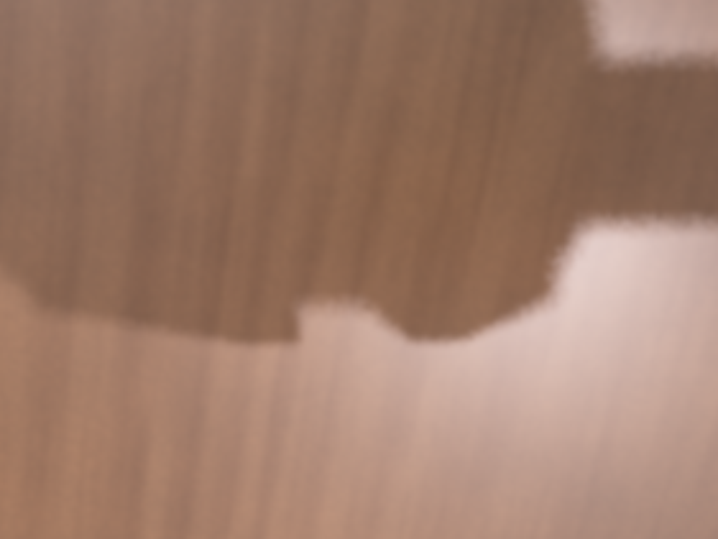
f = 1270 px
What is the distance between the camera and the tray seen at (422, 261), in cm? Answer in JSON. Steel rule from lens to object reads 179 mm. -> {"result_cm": 17.9}
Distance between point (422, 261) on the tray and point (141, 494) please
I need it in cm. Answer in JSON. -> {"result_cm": 5.7}
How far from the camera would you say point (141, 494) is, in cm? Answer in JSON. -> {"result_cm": 19.4}
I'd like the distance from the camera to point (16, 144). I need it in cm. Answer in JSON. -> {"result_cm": 17.6}
